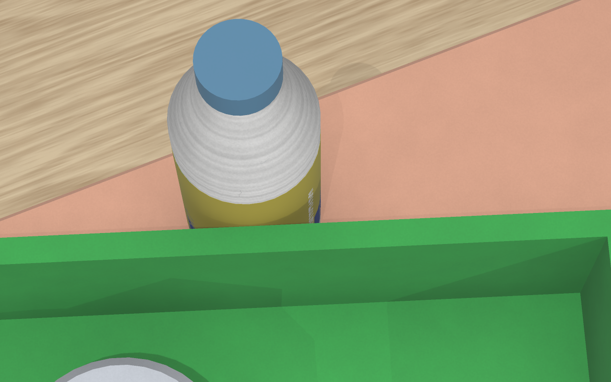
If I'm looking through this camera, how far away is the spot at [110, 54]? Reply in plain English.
I'd say 1.568 meters.
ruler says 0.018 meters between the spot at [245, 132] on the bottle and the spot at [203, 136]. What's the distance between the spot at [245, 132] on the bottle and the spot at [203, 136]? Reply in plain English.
That's given as 0.018 meters.
